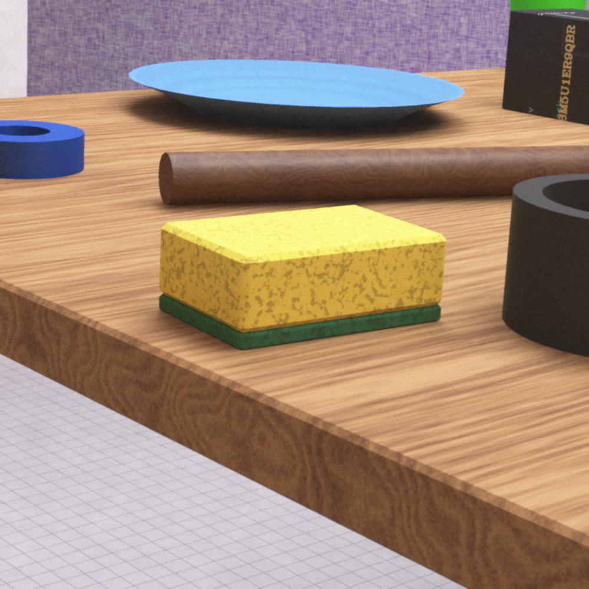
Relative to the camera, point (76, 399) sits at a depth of 275.5 cm.
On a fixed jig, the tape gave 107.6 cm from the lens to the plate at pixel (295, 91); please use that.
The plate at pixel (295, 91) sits 107.6 cm from the camera.
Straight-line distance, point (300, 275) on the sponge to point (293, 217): 5.3 cm.
